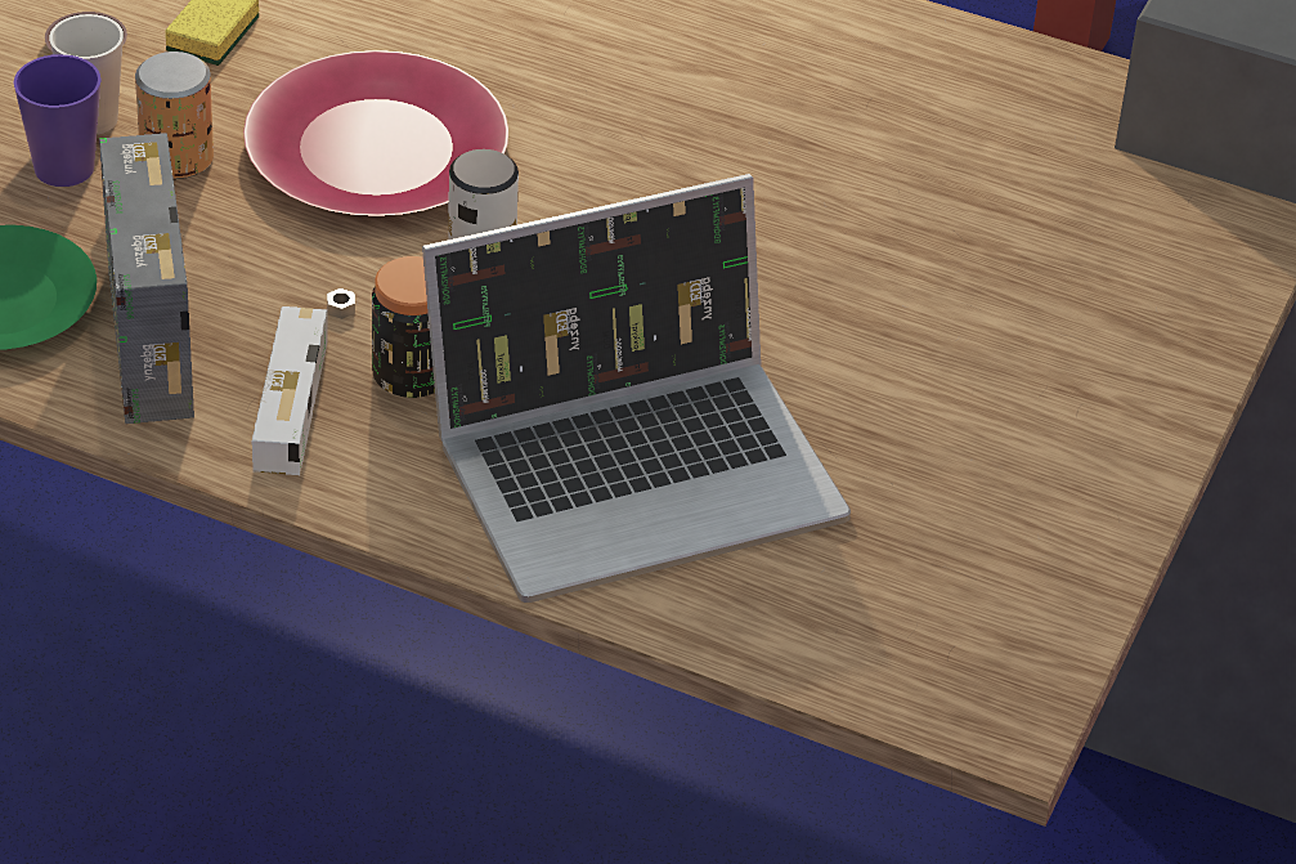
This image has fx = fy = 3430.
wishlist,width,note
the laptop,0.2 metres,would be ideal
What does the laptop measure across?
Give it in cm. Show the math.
Depth ≈ 318.2 cm
Endpoints: (439, 433), (760, 352)
Apparent span = √((760 − 439)² + (433 − 352)²) = 331 px
Physical span = depth × apparent span ÷ focal length = 318.2 × 331 ÷ 3430 = 30.7 cm
